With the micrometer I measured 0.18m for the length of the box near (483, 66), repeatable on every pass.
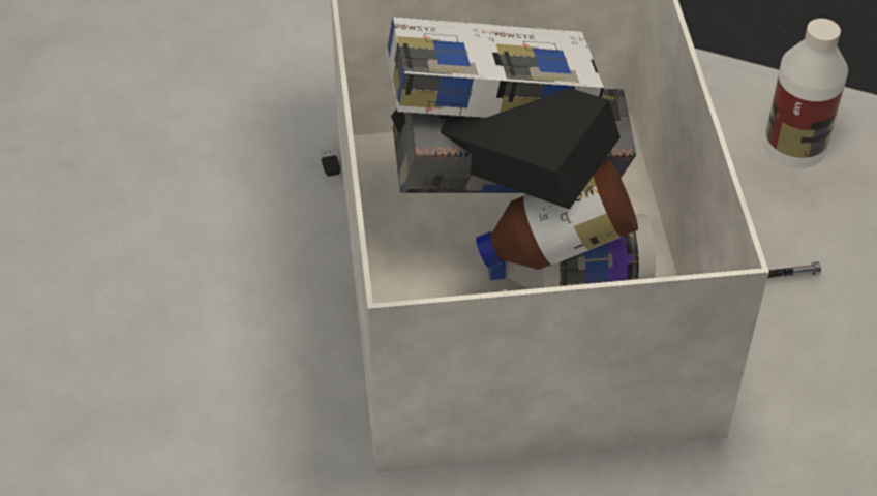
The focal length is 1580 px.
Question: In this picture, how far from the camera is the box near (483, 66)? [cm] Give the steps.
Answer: Physical size = 18.0 cm (from the question)
Edge pixels: (388, 63), (599, 79)
Size in the image = sqrt((599 - 388)^2 + (79 - 63)^2) = 212 px
Depth = focal length * physical size / size in the image = 1580 * 18.0 / 212 = 134.2 cm
